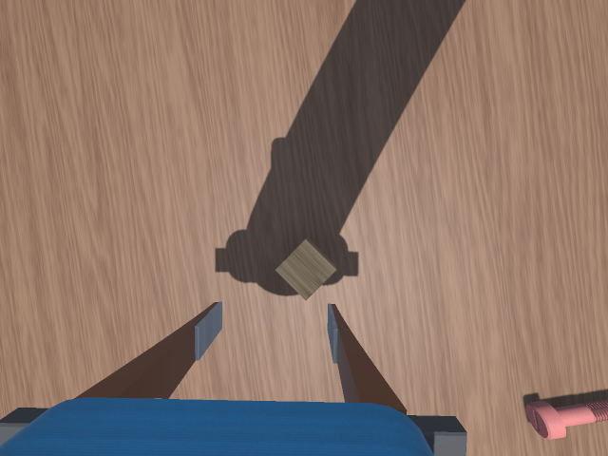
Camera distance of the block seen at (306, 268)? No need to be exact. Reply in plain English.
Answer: Somewhere near 19 centimeters.
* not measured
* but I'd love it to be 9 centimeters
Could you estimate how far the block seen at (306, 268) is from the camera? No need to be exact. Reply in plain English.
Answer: That's 19 centimeters.
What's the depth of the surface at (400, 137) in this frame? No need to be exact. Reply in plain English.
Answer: Roughly 22 centimeters.
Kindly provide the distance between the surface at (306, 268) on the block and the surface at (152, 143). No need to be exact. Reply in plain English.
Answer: That's roughly 17 centimeters.
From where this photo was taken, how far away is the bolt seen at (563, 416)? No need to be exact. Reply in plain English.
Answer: Estimated at 20 centimeters.
